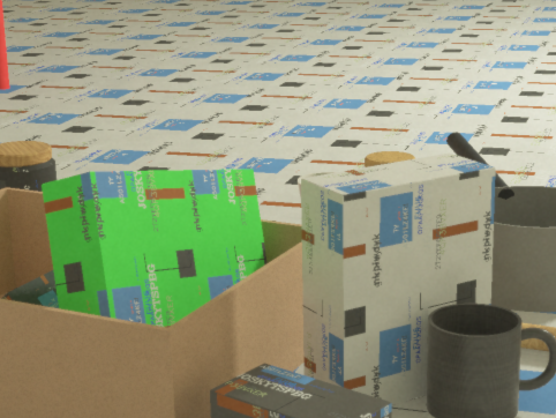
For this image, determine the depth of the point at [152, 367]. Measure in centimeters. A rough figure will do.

About 100 cm from the camera.

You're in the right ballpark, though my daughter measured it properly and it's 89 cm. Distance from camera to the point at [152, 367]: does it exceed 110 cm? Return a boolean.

false

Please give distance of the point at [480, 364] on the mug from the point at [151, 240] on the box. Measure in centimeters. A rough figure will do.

It comes to 27 cm.

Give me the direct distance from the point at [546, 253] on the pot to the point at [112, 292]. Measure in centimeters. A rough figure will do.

44 cm

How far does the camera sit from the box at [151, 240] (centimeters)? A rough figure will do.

Depth: 99 cm.

